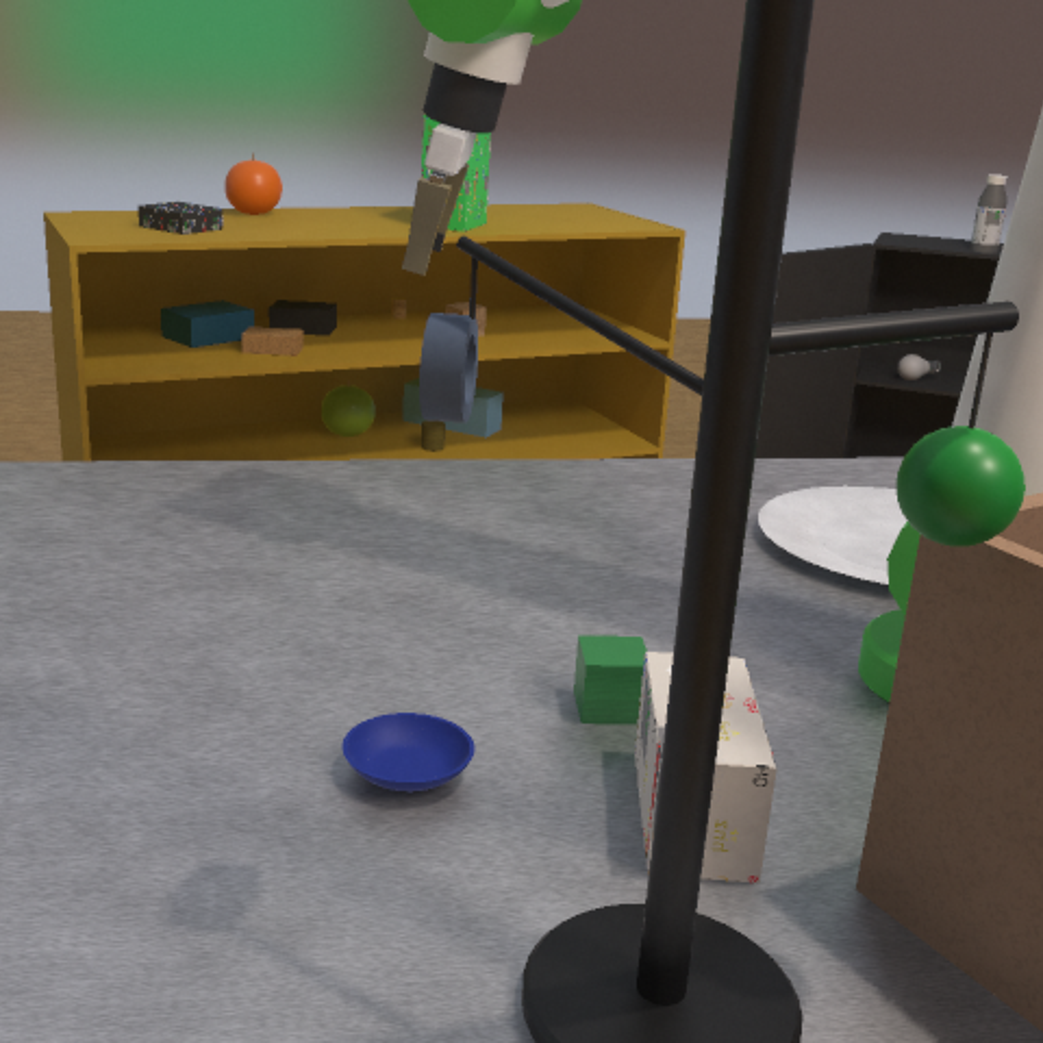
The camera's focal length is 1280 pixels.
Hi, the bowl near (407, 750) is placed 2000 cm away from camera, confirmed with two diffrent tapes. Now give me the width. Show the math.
2000 cm can't be right, so I'll go by the picture.
Distance from the camera ~ 80.0 cm
Edges: (344, 751), (472, 751)
Apparent size = 472 - 344 = 128 px
True size = distance from the camera * apparent size / focal length = 80.0 * 128 / 1280 = 8.0 cm
